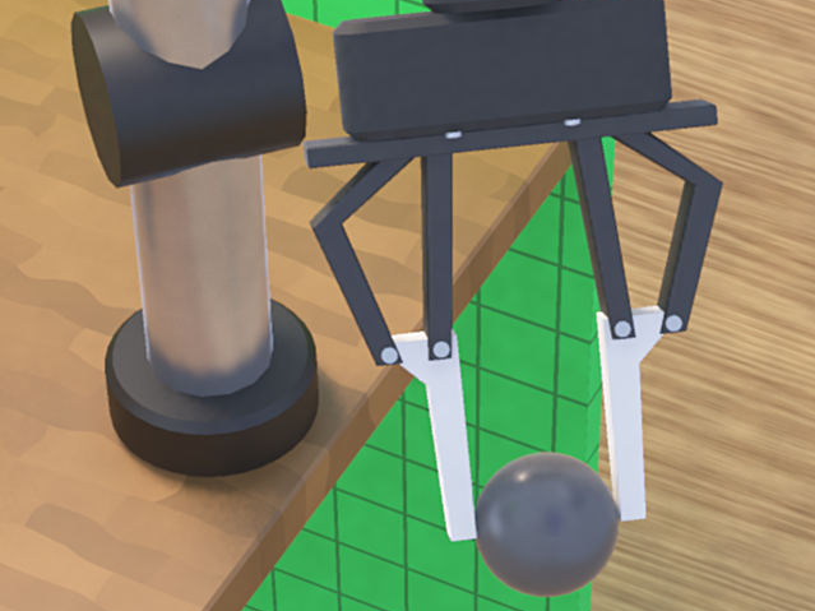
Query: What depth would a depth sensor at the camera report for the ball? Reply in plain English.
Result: Its depth is about 0.847 metres.
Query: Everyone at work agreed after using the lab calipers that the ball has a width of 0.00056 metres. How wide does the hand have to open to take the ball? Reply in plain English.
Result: I think there's been a mix-up: it looks like 0.041 metres, not 0.00056 metres.
